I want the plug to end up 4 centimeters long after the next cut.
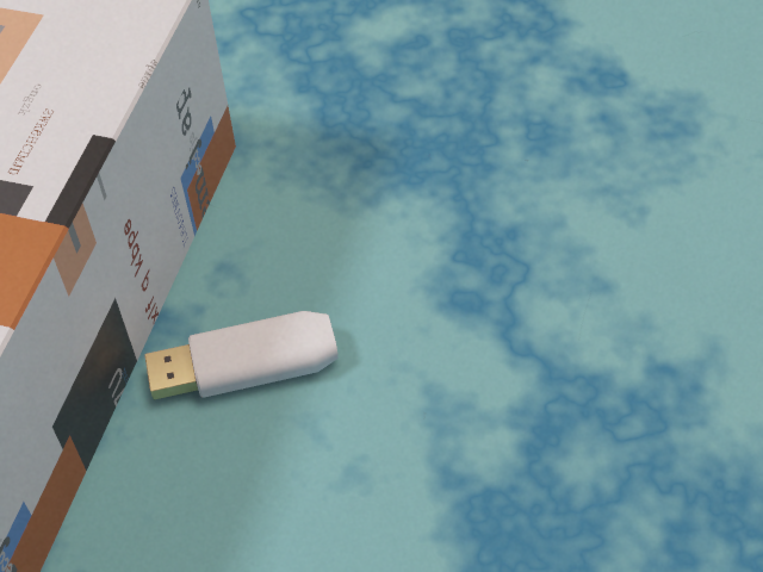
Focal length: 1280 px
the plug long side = 5 centimeters.
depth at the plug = 33 centimeters.
